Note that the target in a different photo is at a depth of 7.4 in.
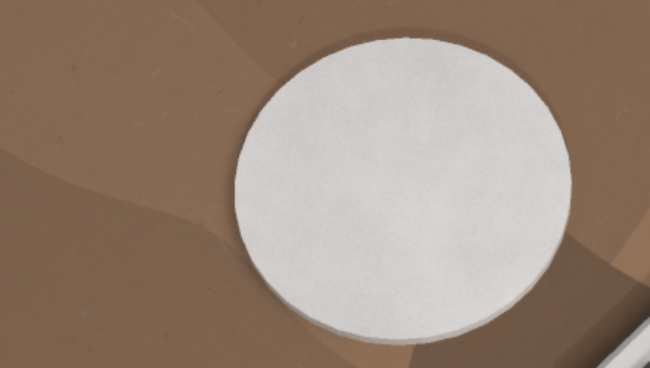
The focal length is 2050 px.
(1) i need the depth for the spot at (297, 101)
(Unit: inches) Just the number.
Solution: 22.8
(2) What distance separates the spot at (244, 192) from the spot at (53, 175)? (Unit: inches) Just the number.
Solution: 2.2
